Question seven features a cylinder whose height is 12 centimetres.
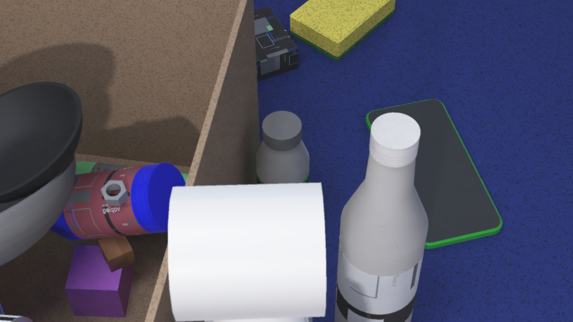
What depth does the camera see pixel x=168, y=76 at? About 75 centimetres
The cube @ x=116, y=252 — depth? About 71 centimetres
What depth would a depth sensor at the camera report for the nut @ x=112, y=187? About 66 centimetres
